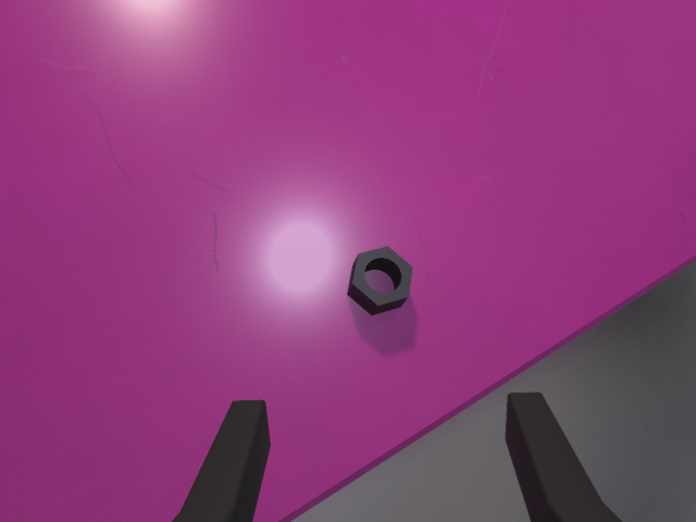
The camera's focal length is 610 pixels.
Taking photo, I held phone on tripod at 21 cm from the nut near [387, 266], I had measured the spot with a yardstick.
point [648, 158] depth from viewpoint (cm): 26
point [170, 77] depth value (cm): 23
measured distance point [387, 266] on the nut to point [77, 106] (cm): 12
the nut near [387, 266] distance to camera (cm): 21
